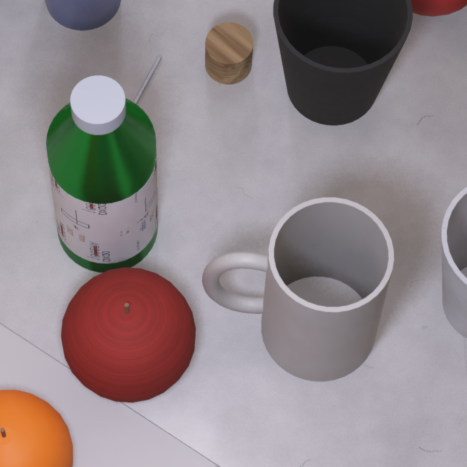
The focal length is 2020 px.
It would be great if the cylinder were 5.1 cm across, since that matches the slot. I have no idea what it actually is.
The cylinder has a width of 3 cm.
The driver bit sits 129.3 cm from the camera.
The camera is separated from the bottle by 112.9 cm.
